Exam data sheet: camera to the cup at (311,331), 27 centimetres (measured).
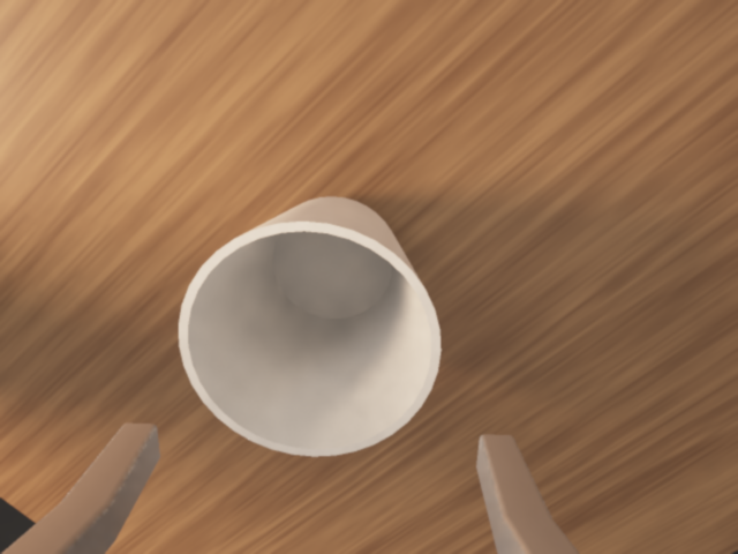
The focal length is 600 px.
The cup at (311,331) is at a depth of 27 centimetres.
